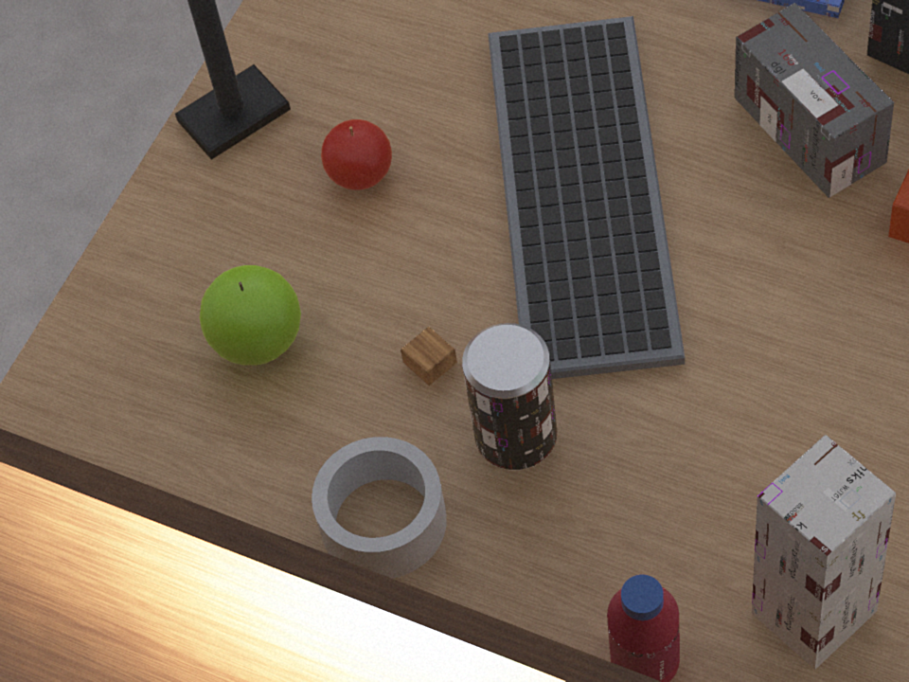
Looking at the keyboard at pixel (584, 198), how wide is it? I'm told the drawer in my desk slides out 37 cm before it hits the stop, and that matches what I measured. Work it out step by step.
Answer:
Depth ≈ 190.3 cm
Edges: (507, 207), (659, 190)
Size in the image = √((659 - 507)² + (207 - 190)²) = 153 px
Focal length ≈ 2260 px
Actual size = depth × size in the image / focal length = 190.3 × 153 / 2260 = 12.9 cm
